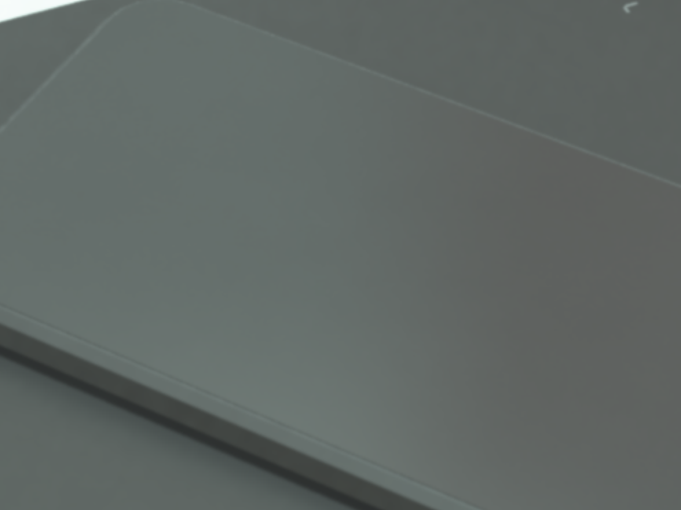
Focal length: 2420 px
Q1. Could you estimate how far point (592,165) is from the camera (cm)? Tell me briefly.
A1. 38.4 cm, roughly.

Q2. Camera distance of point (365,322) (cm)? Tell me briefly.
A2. That's 35.9 cm.

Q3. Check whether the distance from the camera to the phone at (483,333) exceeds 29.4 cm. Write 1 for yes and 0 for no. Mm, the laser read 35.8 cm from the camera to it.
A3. 1

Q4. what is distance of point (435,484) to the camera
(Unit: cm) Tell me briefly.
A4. That's 33.7 cm.

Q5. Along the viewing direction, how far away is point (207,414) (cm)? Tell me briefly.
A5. 34.9 cm from the camera.

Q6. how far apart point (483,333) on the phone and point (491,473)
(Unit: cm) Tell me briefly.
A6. It comes to 2.7 cm.

